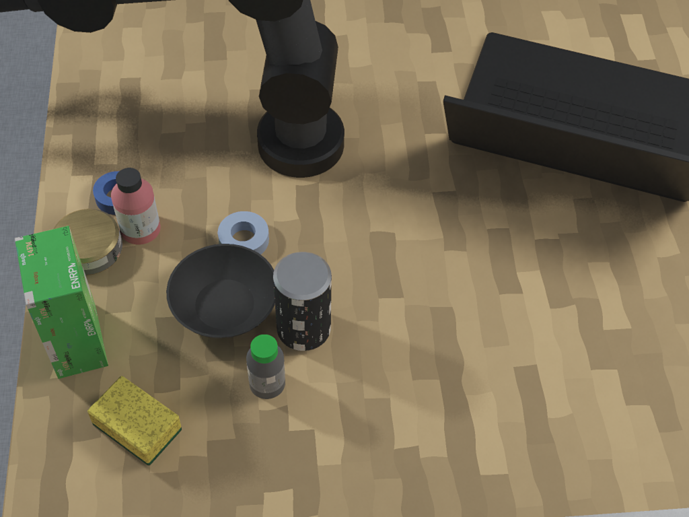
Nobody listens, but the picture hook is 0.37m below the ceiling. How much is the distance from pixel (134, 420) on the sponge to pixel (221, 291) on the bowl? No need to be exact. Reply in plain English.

The Euclidean distance from pixel (134, 420) on the sponge to pixel (221, 291) on the bowl measures 0.21m.

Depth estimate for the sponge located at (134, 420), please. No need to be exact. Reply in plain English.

The distance between the lens and the sponge located at (134, 420) is 1.16m.

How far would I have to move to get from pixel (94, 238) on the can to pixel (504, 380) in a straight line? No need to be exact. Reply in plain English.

The distance from pixel (94, 238) on the can to pixel (504, 380) is 0.54m.

